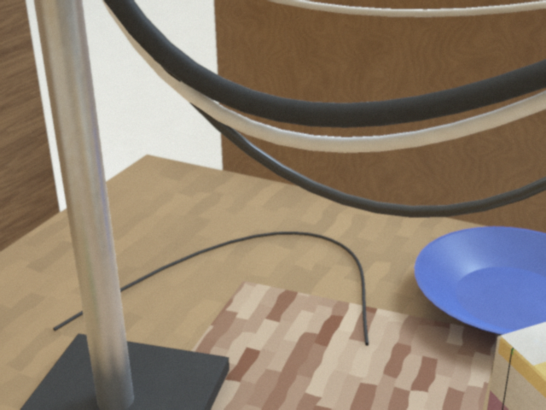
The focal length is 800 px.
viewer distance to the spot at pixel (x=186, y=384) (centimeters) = 53.5
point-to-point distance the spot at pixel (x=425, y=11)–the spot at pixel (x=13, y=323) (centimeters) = 42.1
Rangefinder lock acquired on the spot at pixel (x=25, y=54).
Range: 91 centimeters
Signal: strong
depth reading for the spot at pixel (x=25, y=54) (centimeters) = 91
